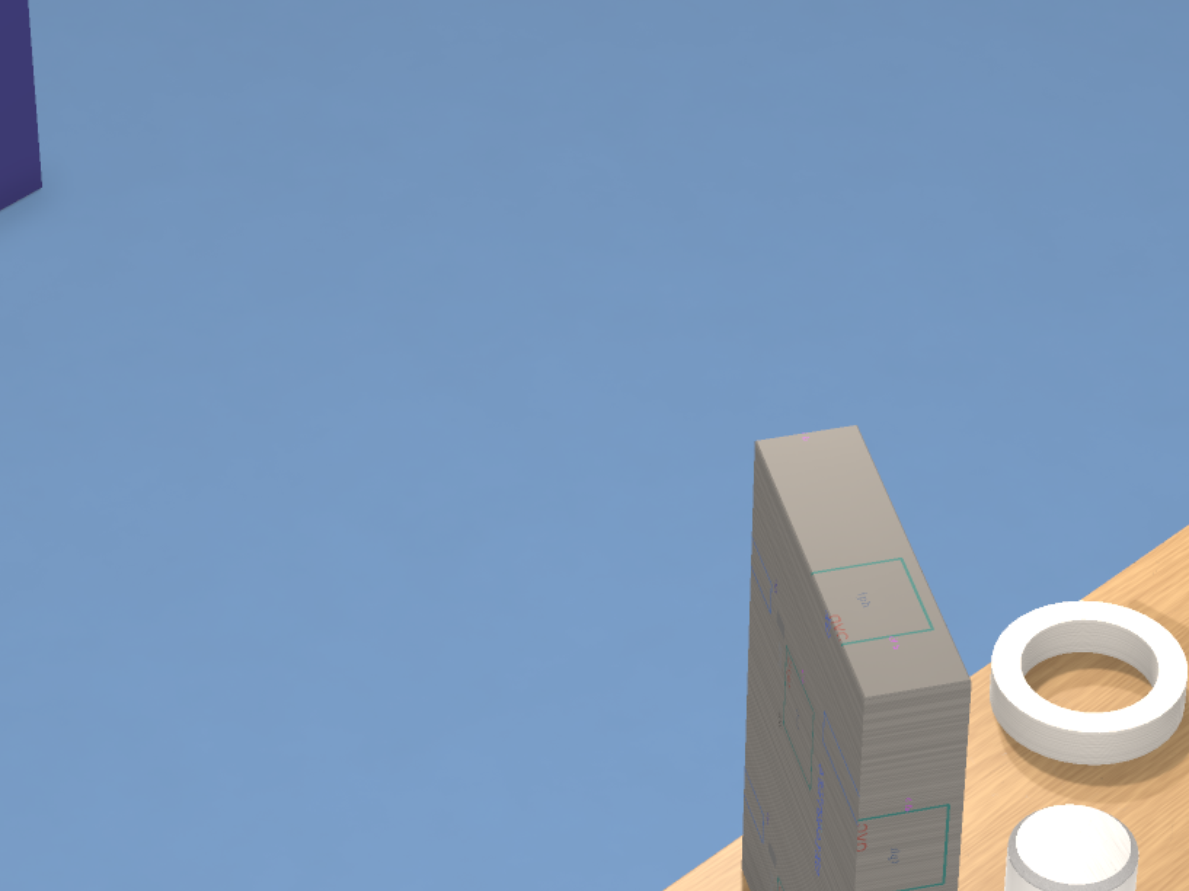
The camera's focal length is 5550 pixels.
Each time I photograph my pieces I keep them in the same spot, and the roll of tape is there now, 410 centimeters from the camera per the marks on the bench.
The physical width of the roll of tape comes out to 15 centimeters.
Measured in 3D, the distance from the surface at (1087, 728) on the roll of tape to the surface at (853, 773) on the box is 50 centimeters.
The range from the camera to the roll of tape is 410 centimeters.
